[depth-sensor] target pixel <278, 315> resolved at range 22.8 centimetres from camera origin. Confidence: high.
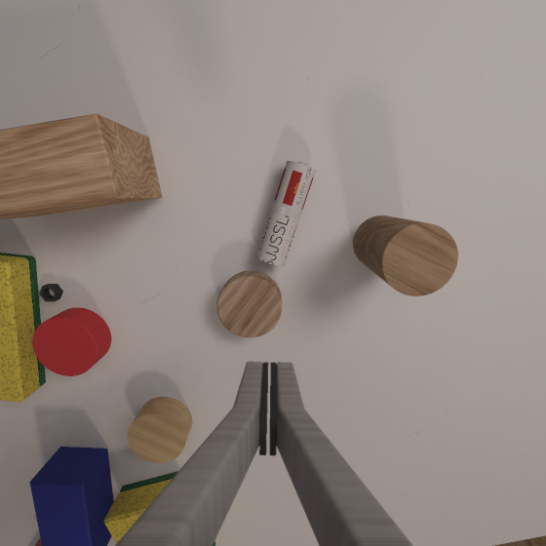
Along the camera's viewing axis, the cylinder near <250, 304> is 22.6 centimetres out.
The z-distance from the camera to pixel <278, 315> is 22.8 centimetres.
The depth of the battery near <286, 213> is 20.9 centimetres.
